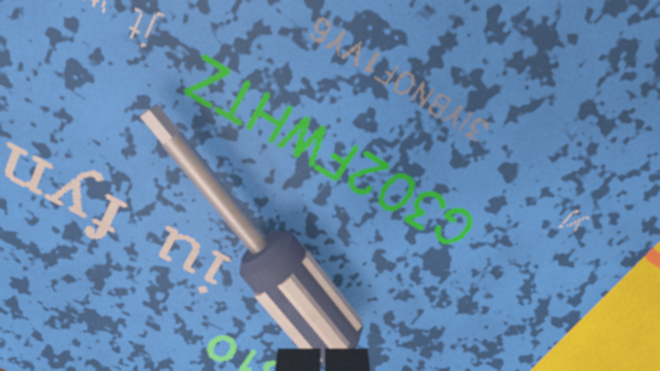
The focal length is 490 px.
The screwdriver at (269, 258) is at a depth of 146 mm.
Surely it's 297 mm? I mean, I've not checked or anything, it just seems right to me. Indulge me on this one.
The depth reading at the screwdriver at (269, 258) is 146 mm.
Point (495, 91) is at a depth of 144 mm.
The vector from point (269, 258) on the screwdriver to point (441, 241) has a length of 59 mm.
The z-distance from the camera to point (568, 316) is 173 mm.
